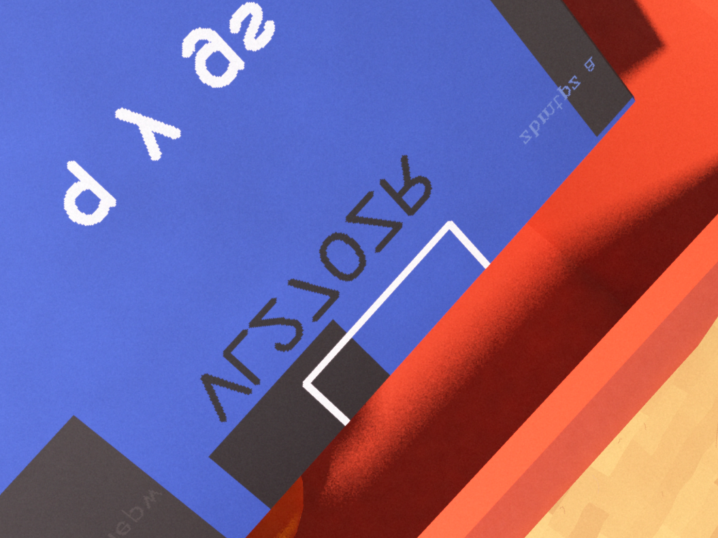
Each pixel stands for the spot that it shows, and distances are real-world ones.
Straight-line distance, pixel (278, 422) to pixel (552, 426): 6.9 centimeters.
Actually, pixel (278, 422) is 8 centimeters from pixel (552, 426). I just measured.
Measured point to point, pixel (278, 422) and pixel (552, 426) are 8 centimeters apart.
